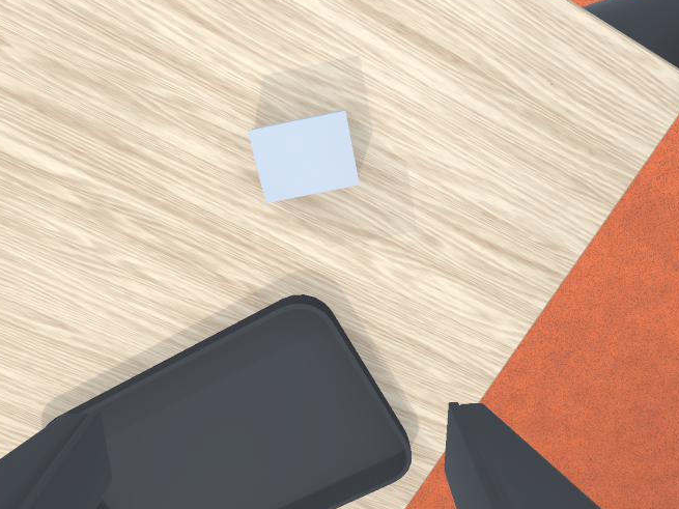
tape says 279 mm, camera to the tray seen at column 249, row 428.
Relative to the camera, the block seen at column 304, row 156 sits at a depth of 216 mm.
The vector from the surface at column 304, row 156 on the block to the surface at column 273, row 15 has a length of 63 mm.
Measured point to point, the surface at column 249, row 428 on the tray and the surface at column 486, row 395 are 790 mm apart.
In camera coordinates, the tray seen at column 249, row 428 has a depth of 279 mm.
